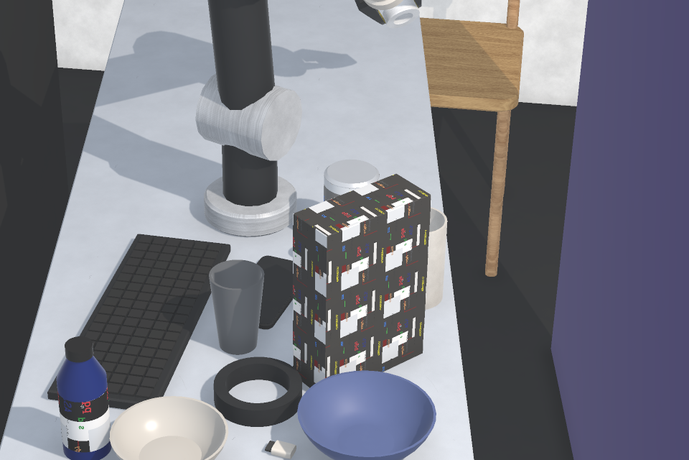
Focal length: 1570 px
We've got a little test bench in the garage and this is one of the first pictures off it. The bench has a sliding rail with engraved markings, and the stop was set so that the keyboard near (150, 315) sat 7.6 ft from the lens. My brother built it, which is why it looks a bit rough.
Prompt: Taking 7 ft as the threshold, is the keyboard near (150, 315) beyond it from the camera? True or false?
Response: True

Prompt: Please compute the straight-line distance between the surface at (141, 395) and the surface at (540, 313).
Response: 7.2 ft

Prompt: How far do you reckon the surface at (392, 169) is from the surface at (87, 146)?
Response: It comes to 1.8 ft.

